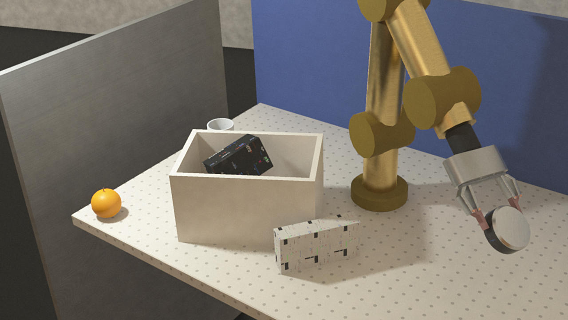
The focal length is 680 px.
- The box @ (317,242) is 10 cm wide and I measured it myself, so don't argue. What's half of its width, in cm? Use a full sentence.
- Going by the figure you gave, it's 5 cm.
